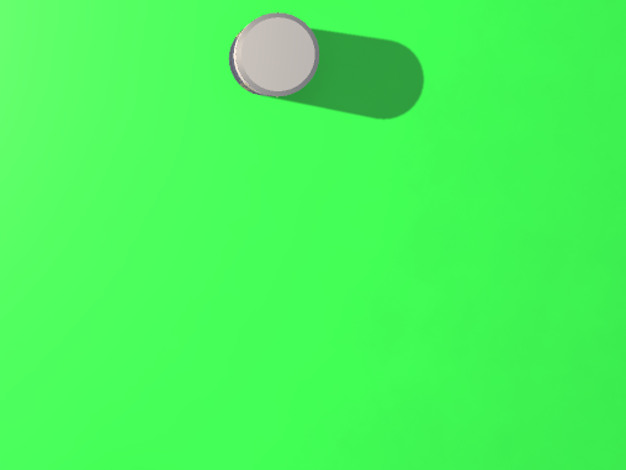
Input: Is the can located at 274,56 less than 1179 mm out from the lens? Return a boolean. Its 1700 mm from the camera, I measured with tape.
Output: false
